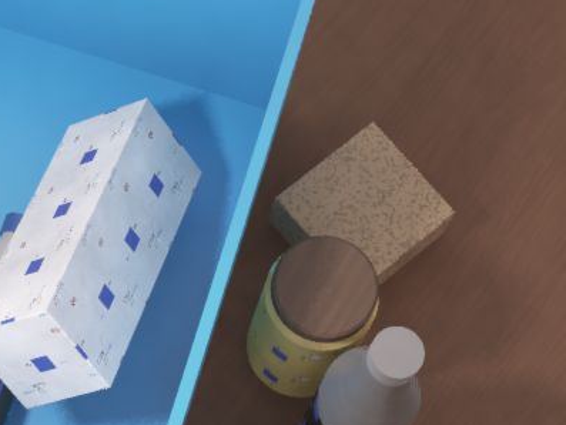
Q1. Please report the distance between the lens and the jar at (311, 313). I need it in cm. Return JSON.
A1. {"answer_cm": 117.8}

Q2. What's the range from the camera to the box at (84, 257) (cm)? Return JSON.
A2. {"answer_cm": 117.2}

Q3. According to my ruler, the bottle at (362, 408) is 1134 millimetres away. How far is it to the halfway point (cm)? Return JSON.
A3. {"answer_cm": 56.7}

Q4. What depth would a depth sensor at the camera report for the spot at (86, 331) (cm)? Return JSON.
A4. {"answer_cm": 115.4}

